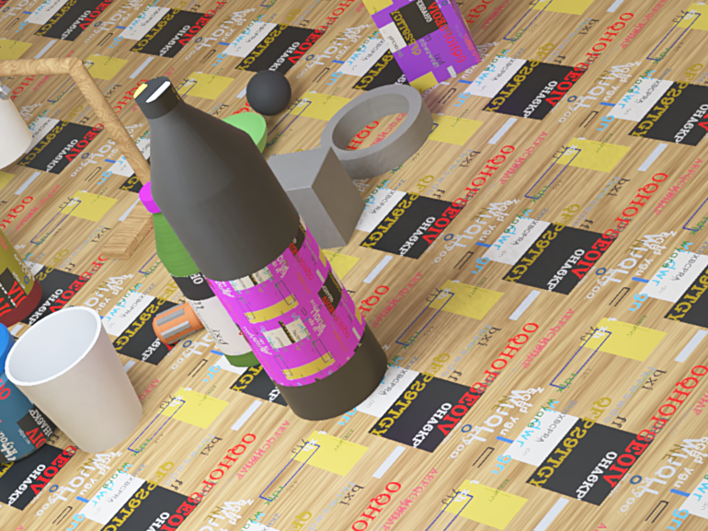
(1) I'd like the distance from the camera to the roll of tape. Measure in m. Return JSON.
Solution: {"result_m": 2.31}
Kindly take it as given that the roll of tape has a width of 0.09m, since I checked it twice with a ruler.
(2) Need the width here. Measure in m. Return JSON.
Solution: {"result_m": 0.09}
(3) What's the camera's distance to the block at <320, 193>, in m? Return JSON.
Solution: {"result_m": 2.25}
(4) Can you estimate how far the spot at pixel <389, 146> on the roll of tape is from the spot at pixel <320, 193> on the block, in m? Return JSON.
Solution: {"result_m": 0.1}
